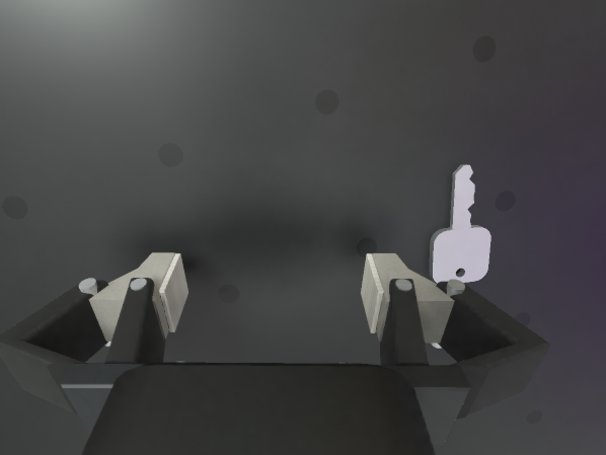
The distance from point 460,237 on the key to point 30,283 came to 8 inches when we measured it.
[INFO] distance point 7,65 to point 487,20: 8 inches
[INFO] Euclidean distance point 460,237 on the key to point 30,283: 8 inches
